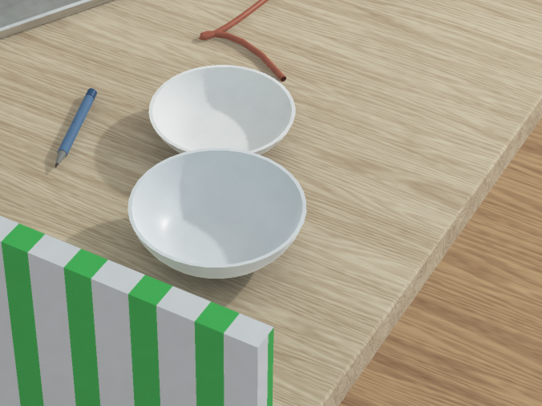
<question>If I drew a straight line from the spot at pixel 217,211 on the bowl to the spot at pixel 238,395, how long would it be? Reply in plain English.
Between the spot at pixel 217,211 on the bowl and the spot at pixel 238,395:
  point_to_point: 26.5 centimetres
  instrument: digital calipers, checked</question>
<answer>It's 26.5 centimetres, as stated.</answer>
